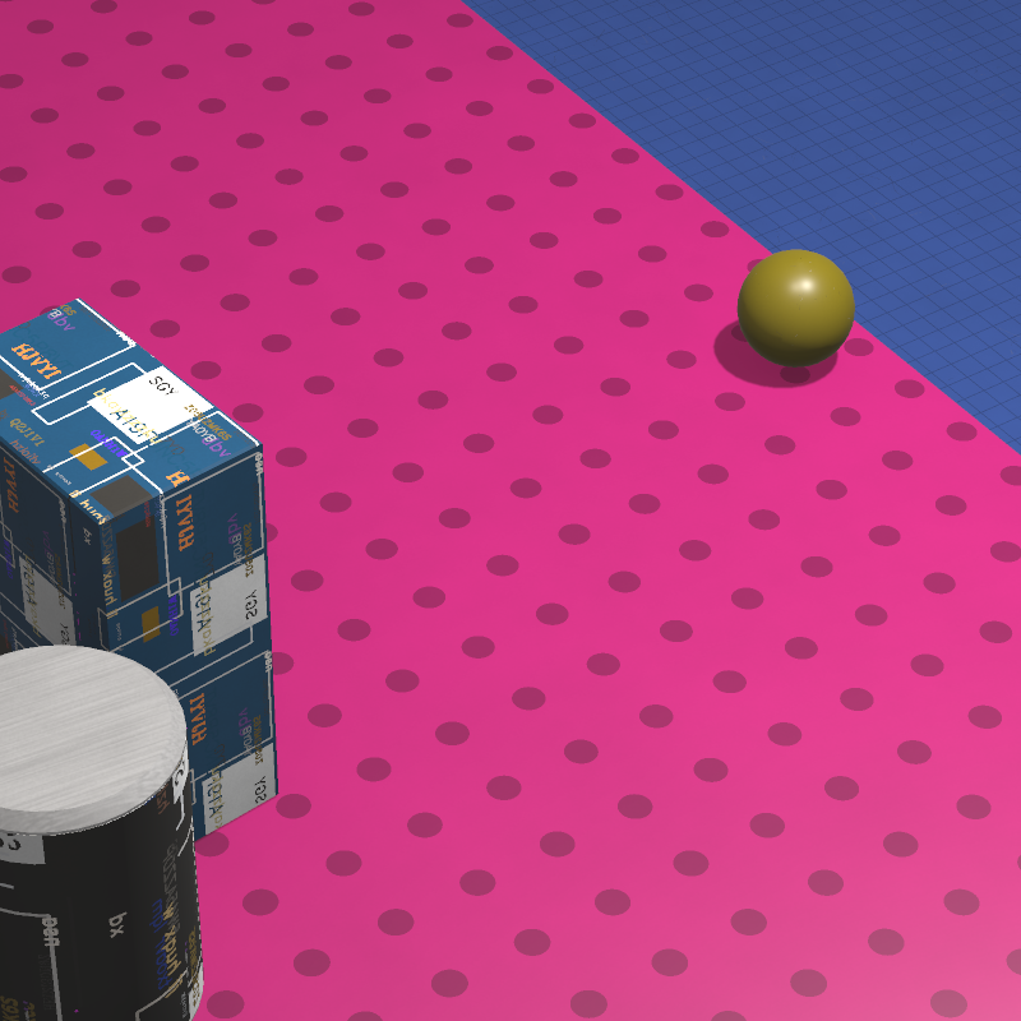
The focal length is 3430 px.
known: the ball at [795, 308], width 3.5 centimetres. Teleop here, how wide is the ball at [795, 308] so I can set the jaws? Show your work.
True size = 3.5 cm (given)
No estimate is needed, so the answer is 3.5 cm.
